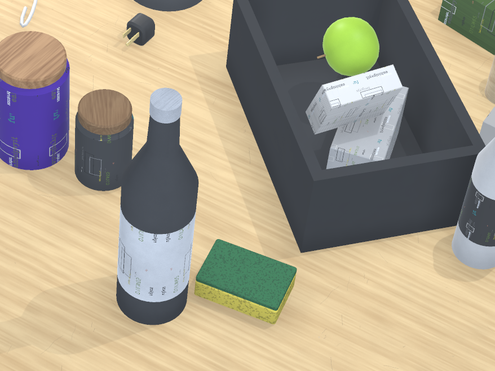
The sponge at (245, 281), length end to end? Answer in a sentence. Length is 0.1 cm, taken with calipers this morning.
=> About 0.1 meters, going by the photo. Is 0.1 cm a typo?
